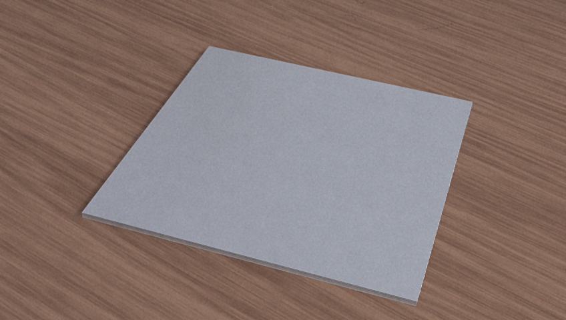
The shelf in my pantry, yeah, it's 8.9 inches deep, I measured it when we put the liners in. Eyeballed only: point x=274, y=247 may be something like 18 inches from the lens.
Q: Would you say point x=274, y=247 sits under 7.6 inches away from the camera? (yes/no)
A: No
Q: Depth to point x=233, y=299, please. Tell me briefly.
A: Somewhere near 9.6 inches.
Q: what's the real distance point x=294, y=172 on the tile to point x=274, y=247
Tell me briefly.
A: Roughly 1.4 inches.
